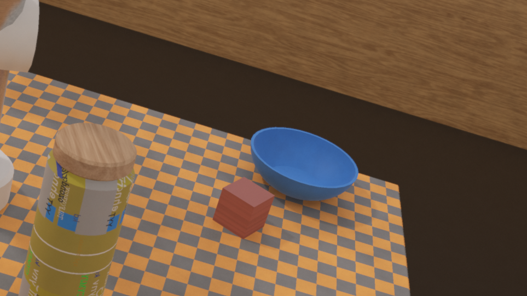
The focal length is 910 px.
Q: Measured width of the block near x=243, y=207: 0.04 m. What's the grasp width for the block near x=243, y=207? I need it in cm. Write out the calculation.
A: Physical size ~ 4.0 cm (given)
There's nothing to calculate: the width is 4.0 cm.
